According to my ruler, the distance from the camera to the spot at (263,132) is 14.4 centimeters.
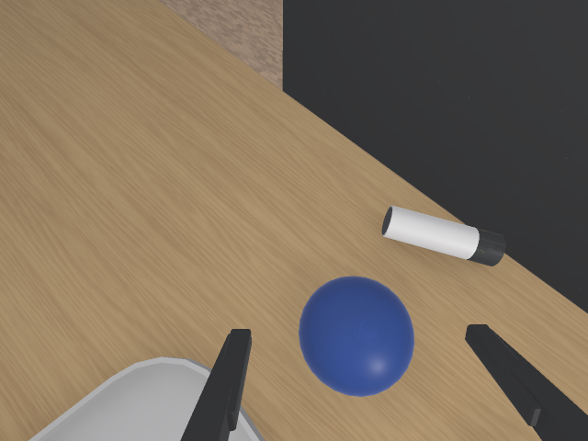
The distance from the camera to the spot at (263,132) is 14.4 centimeters.
